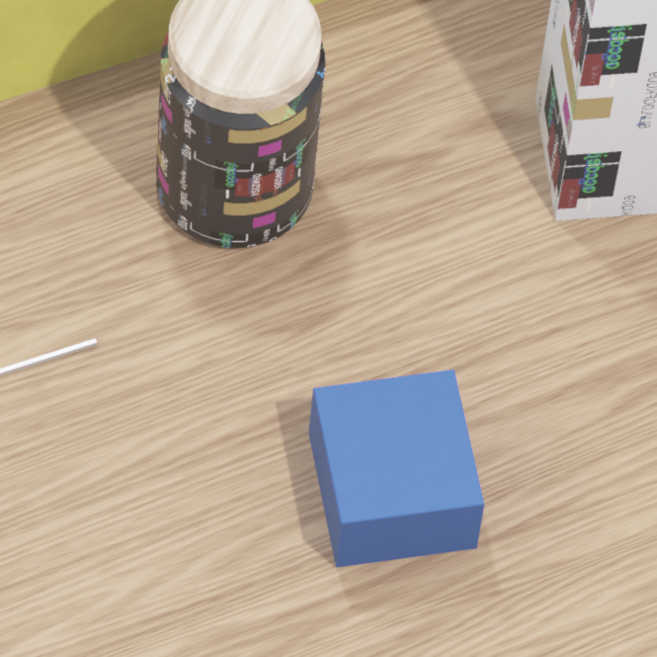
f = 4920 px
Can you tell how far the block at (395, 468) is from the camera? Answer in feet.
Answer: Depth: 6.2ft.
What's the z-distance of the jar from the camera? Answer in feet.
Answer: Roughly 6.2ft.
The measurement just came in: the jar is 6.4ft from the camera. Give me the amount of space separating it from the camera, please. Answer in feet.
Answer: Using the given value, 6.4ft.
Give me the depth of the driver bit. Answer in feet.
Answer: Depth: 6.6ft.
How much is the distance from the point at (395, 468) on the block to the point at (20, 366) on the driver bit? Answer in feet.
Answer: I get 0.5ft.
